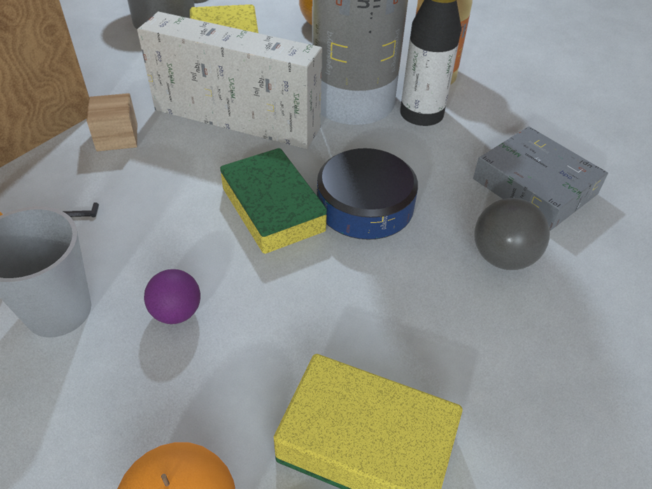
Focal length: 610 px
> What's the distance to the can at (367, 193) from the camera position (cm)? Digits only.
49.8
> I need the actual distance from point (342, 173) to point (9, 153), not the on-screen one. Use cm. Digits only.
31
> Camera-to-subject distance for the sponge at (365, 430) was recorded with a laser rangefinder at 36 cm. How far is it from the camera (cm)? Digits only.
36
